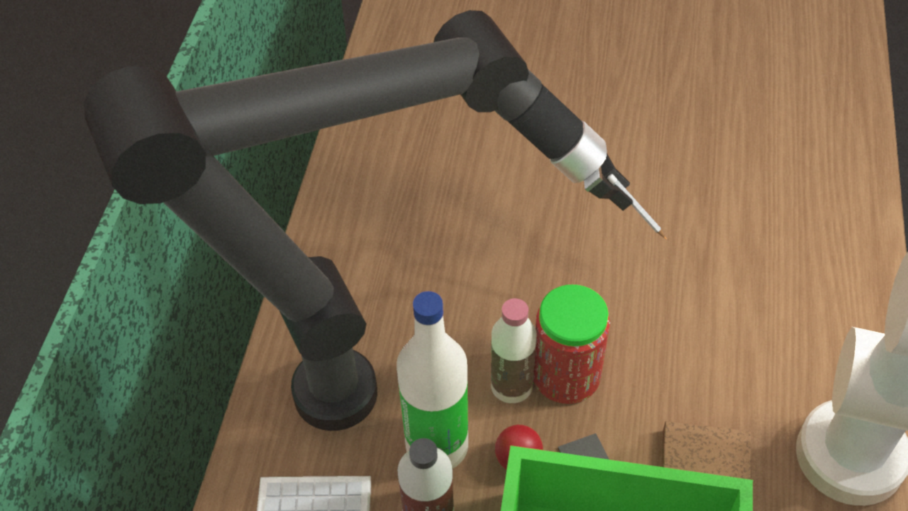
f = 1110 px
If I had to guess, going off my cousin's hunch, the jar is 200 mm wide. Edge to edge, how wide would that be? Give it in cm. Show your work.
Depth: about 129.3 cm
Edges: (536, 342), (605, 345)
Size in the image = sqrt((605 - 536)^2 + (345 - 342)^2) = 69 px
Actual size = depth * size in the image / focal length = 129.3 * 69 / 1110 = 8.0 cm
